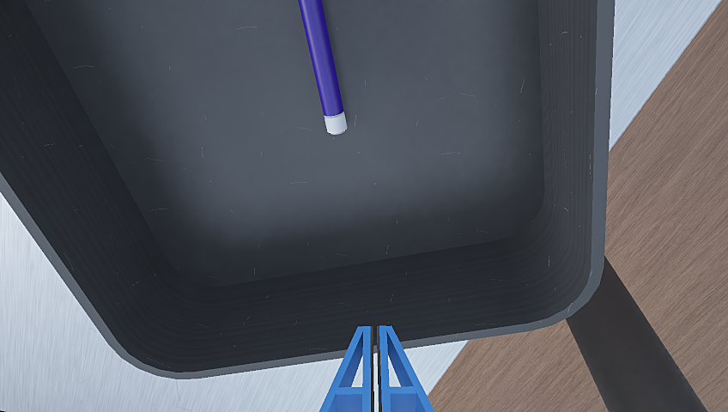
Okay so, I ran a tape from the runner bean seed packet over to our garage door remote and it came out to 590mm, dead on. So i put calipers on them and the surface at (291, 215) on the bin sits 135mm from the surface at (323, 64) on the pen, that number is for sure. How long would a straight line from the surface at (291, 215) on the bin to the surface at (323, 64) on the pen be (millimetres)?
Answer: According to the information above, 135mm.
